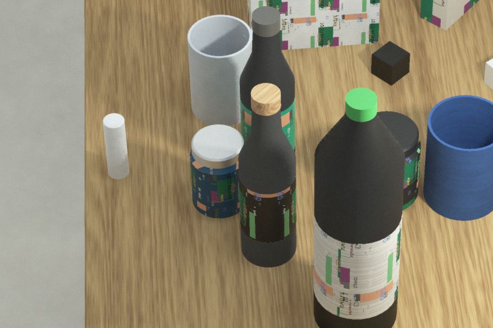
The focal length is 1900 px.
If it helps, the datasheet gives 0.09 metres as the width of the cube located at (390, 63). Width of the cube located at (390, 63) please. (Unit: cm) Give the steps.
Actual span = 9.0 cm (as stated)
Answer: 9.0 cm
